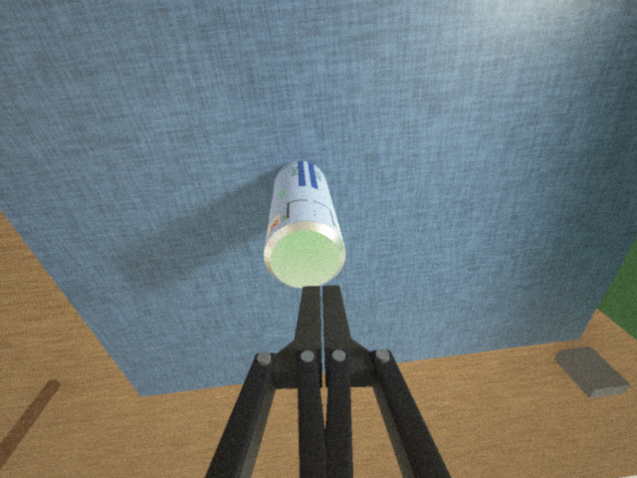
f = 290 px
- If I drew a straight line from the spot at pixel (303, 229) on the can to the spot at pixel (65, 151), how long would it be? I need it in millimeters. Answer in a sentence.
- I'd say 252 mm.
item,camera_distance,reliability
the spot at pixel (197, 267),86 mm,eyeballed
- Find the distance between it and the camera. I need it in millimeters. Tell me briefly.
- 342 mm or so.
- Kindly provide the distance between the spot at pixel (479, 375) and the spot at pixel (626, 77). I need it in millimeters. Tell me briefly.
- Looks like 2356 mm.
